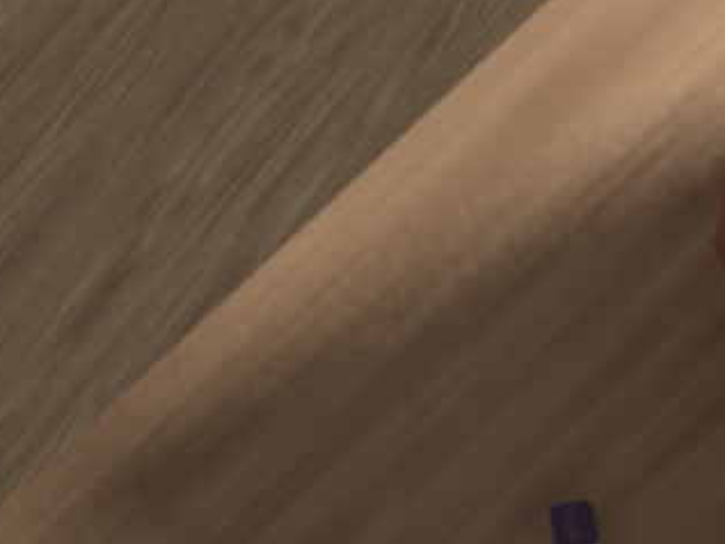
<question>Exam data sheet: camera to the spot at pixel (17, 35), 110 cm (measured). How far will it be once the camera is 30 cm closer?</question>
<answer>That would be 80 cm.</answer>
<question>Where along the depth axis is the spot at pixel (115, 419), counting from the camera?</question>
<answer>The depth is 31 cm.</answer>
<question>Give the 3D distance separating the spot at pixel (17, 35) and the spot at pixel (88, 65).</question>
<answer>It comes to 6.4 cm.</answer>
